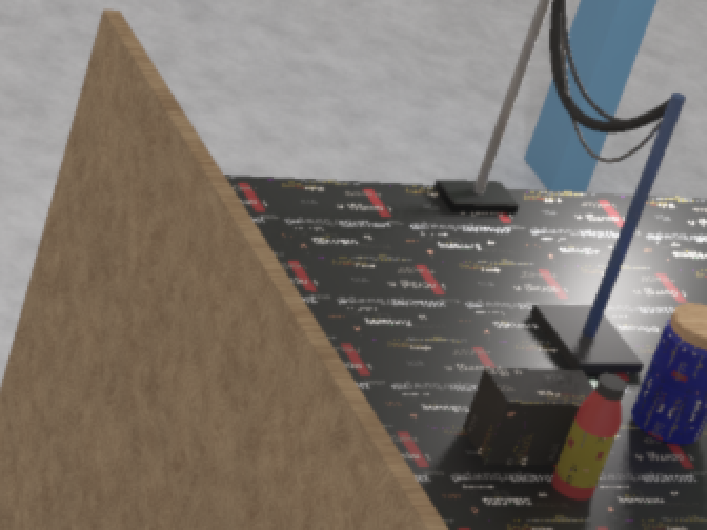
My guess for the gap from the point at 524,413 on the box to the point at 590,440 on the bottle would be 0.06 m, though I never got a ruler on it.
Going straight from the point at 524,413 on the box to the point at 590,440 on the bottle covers 0.07 m.
